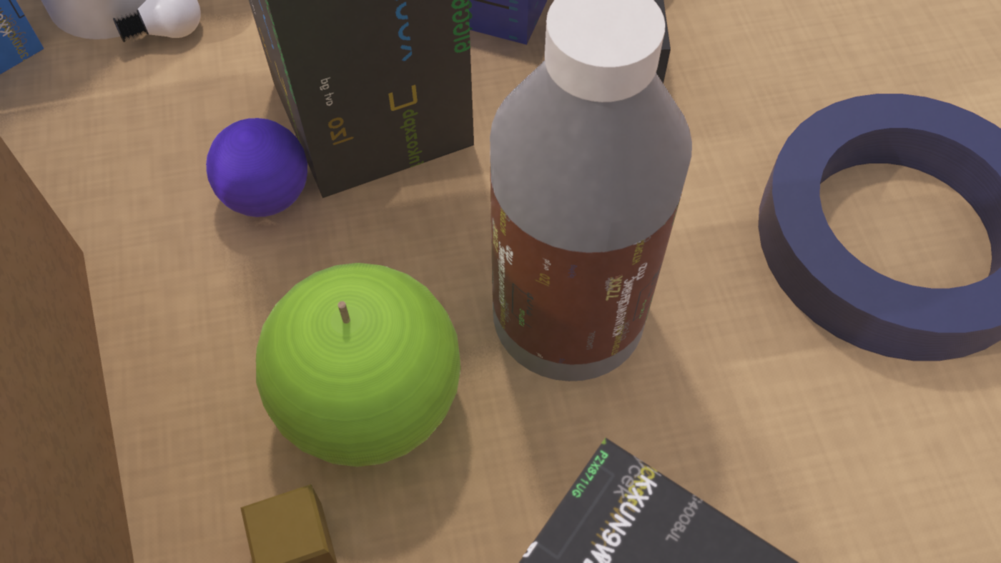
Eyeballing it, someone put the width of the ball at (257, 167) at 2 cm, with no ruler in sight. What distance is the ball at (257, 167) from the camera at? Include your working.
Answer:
Physical span ≈ 3.9 cm
Endpoints: (206, 167), (307, 167)
Span in pixels = 307 − 206 = 101 px
Focal length ≈ 960 px
Distance from the camera = focal length × physical span ÷ span in pixels = 960 × 3.9 ÷ 101 = 37.1 cm
